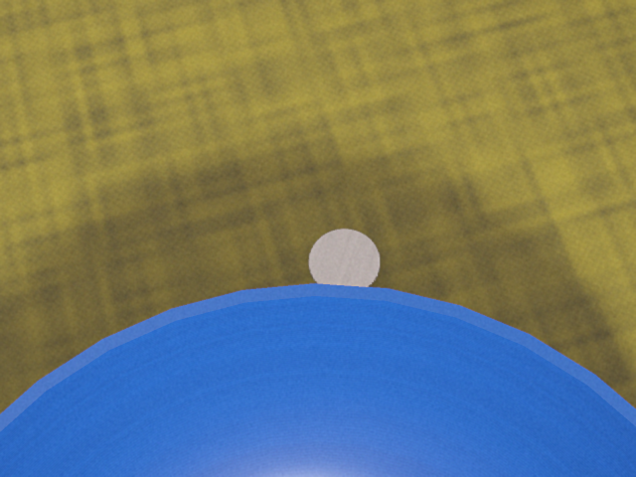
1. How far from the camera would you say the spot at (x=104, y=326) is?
11.5 in
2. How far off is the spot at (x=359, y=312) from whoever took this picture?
9.2 in
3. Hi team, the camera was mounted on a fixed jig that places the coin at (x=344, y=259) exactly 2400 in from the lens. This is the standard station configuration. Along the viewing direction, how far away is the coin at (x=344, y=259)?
2400 in can't be right. It looks like about 11.8 in.
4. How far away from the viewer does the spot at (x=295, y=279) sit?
11.7 in
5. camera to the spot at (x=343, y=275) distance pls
11.7 in
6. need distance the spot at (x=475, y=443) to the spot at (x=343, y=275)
2.7 in
